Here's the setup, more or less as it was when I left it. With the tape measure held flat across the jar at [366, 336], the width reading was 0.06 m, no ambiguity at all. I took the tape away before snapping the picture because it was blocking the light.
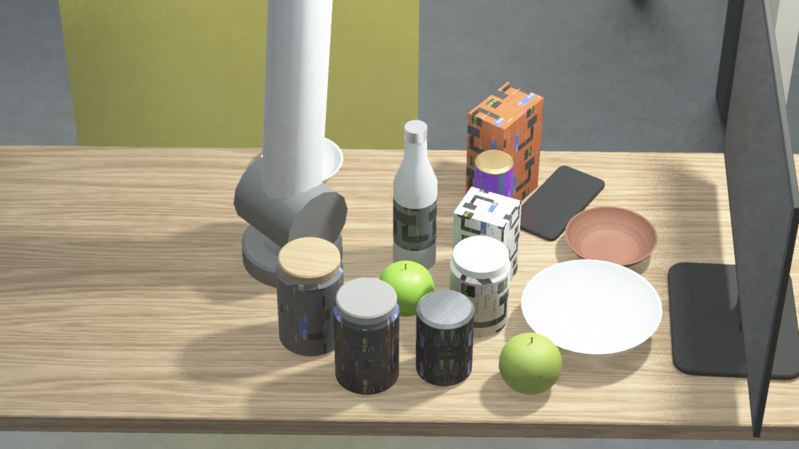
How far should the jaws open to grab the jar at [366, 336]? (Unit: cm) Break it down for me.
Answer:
Actual size = 6.0 cm, as given
No estimate is needed, so the answer is 6.0 cm.
